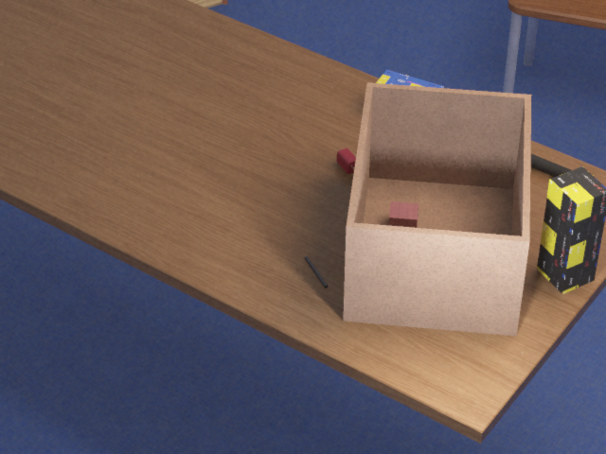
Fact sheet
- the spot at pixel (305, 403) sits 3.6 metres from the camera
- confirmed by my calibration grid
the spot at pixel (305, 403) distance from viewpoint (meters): 3.6
